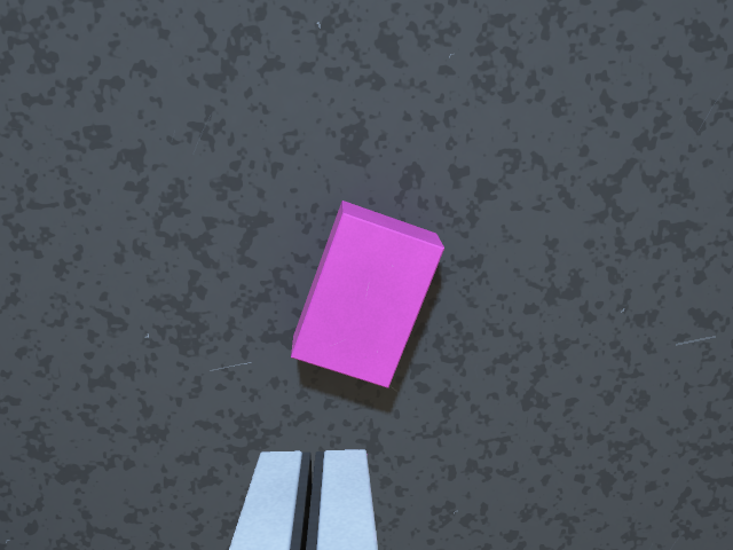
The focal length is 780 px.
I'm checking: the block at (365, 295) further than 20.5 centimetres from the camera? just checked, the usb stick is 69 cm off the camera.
Yes.
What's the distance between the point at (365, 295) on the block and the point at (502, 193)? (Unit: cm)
6 centimetres.
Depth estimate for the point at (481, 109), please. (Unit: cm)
25.9 centimetres.
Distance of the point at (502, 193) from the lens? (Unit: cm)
26.7 centimetres.
